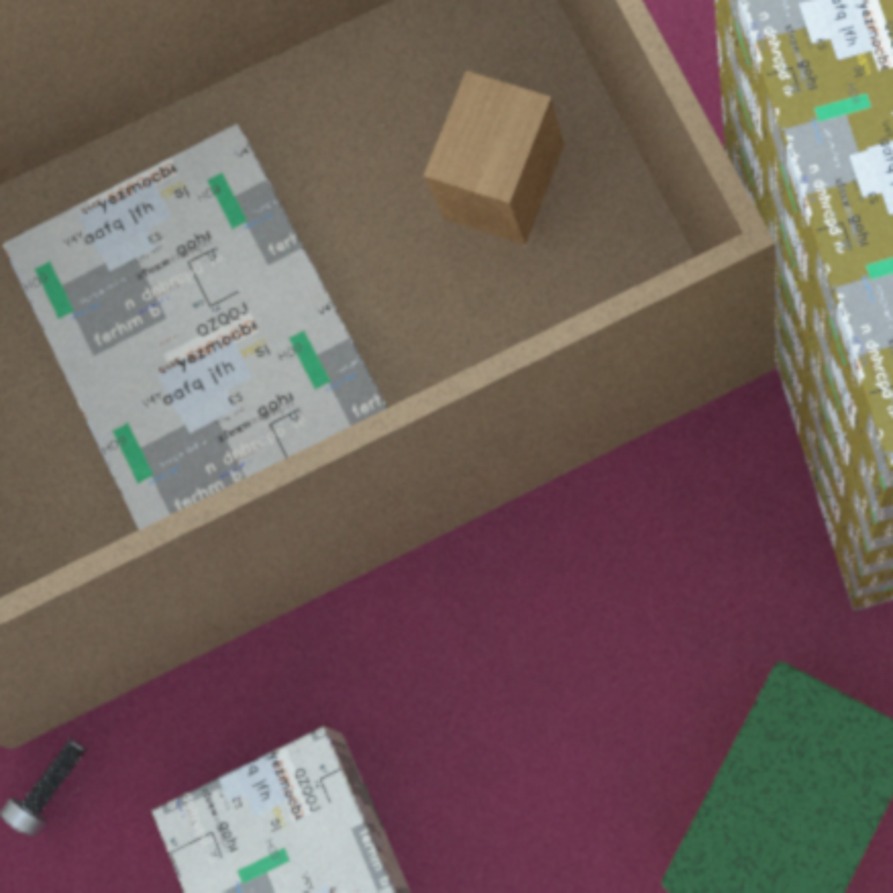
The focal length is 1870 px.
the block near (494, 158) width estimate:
56 millimeters
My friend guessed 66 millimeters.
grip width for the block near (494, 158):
56 millimeters
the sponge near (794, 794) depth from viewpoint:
776 millimeters
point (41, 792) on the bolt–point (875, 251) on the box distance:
466 millimeters
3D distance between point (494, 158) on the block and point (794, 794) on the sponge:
306 millimeters
